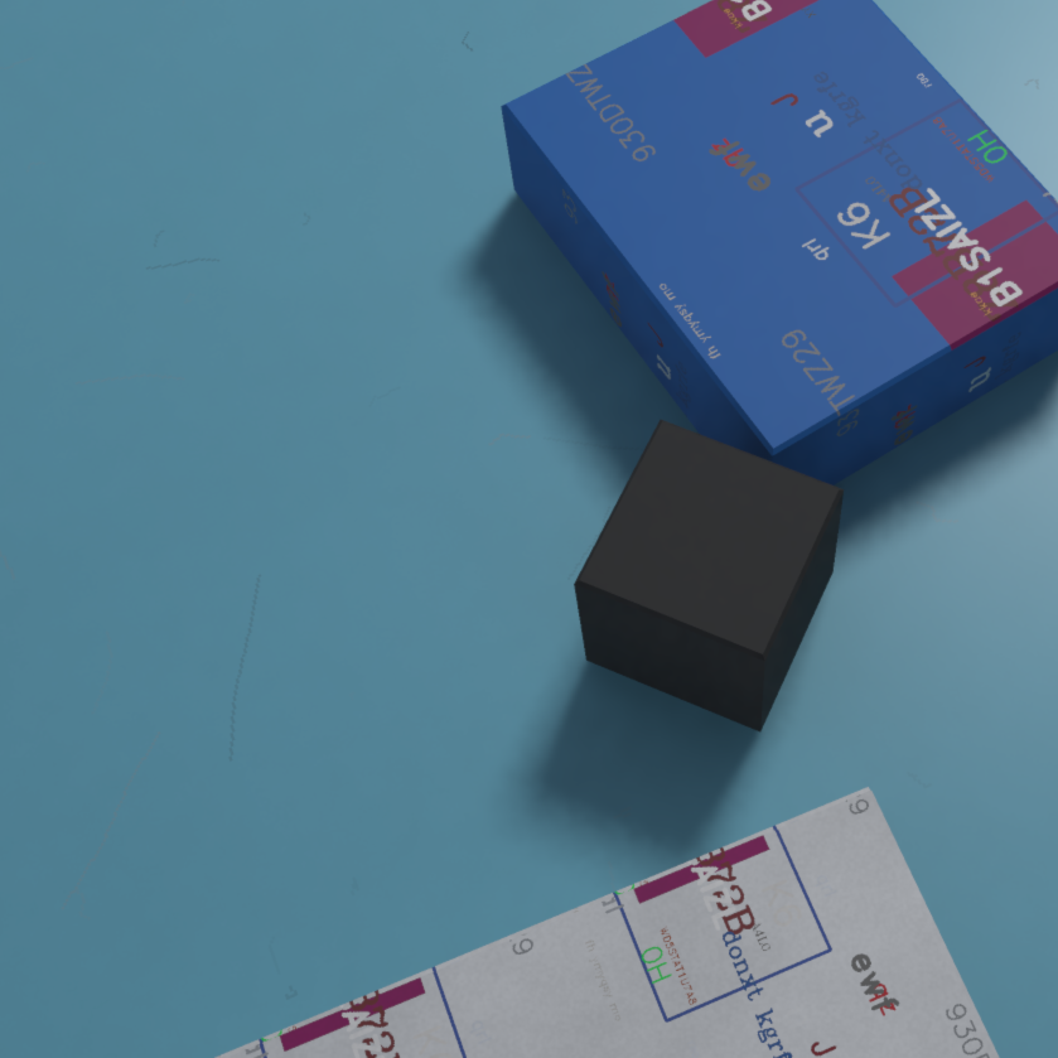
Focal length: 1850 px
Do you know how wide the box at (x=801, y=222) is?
approx. 0.08 metres
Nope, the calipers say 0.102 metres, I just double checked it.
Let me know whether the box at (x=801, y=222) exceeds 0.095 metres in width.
yes
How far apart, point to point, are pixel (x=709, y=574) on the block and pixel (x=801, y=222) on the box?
approx. 0.099 metres
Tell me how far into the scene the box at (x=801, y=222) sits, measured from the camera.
approx. 0.441 metres
